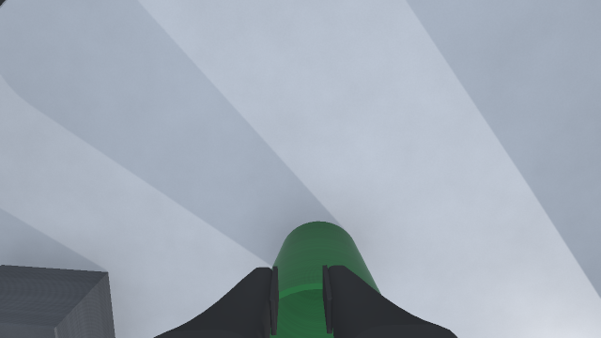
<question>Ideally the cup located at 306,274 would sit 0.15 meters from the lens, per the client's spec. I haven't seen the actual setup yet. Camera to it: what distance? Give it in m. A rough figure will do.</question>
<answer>0.17 meters.</answer>
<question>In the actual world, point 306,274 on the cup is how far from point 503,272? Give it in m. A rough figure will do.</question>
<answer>0.16 meters.</answer>
